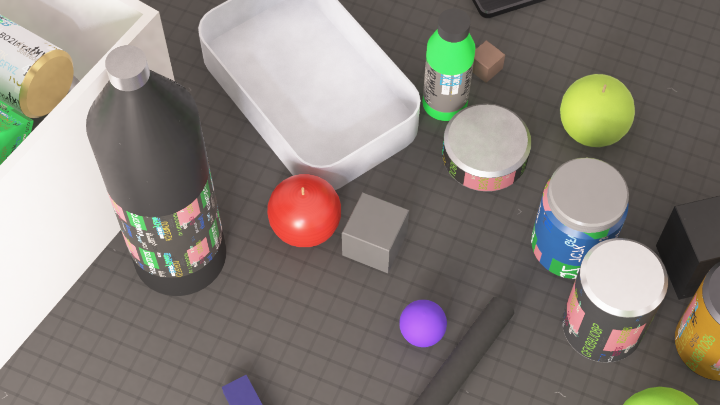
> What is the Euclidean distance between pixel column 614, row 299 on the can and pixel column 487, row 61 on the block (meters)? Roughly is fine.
0.33 metres
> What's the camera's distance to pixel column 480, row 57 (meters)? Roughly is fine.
1.23 metres
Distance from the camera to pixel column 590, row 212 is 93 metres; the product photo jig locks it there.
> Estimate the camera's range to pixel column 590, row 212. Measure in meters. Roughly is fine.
It looks closer to 1.05 metres, so I'd double-check that 93 metres.
